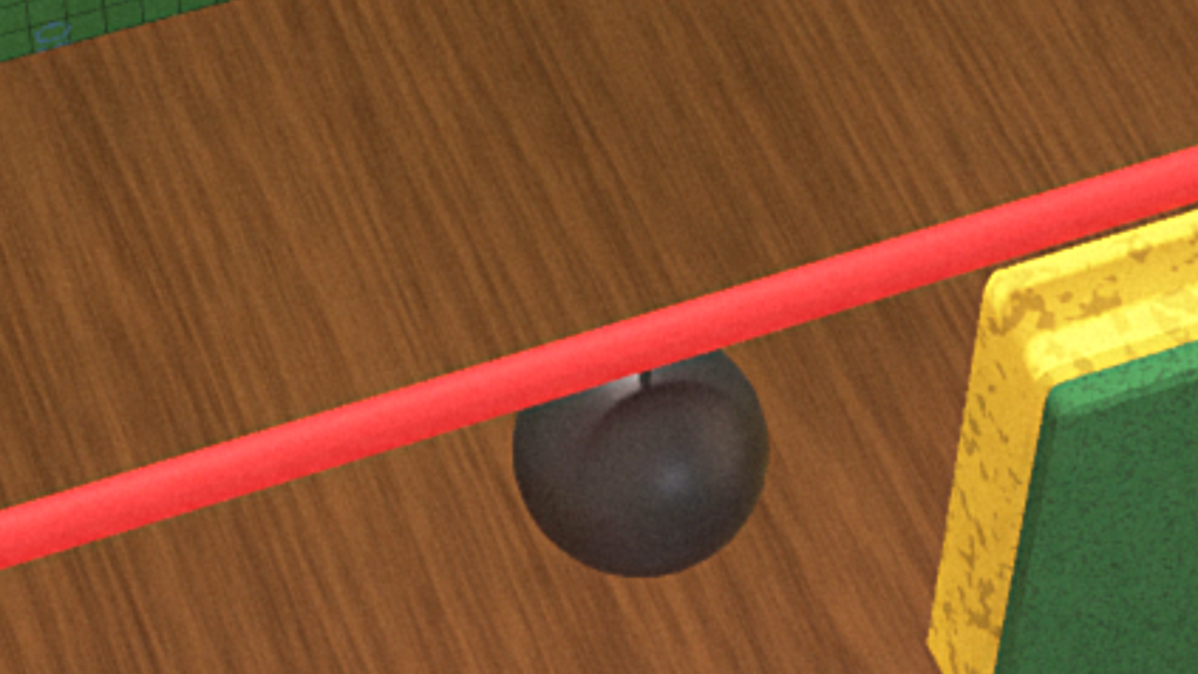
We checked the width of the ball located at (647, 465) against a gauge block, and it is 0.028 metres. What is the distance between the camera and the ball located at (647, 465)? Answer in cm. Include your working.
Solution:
Actual size = 2.8 cm (from the question)
Edge pixels: (531, 511), (767, 439)
Apparent size = sqrt((767 - 531)**2 + (511 - 439)**2) = 247 px
Focal length ~ 4060 px
Distance = focal length * actual size / apparent size = 4060 * 2.8 / 247 = 46.0 cm
